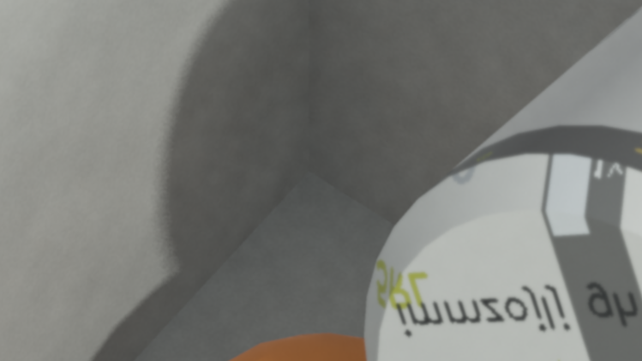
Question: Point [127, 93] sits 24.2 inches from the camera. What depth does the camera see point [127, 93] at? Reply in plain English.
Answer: From what you told me, 24.2 inches.

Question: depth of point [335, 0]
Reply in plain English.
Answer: The depth is 26.1 inches.

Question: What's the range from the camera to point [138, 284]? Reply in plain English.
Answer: It's 26.5 inches away.

